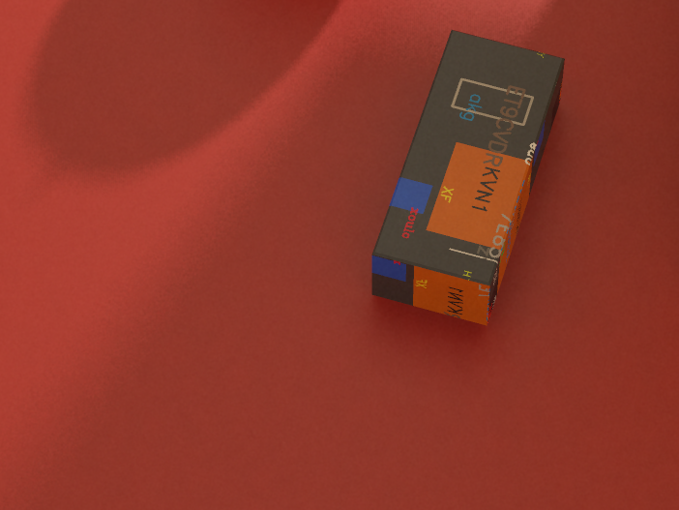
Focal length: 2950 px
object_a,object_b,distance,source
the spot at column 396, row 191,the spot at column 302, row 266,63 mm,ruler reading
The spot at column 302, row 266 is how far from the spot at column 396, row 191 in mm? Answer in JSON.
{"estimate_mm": 63}
